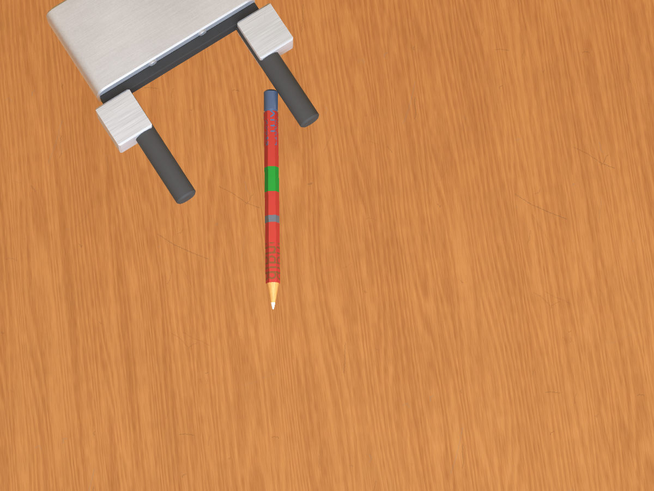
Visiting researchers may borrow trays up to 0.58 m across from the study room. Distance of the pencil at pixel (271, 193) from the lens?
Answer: 1.33 m
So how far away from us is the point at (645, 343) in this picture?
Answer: 2.33 m
